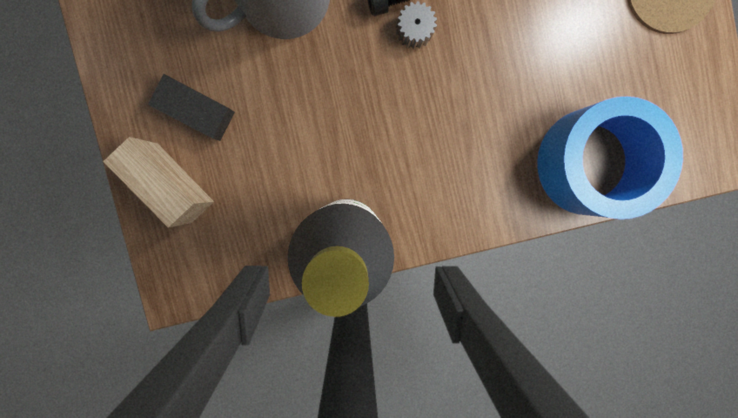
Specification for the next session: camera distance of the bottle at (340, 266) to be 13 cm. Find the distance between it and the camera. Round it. 16 cm
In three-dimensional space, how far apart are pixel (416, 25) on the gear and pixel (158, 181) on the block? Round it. 27 cm
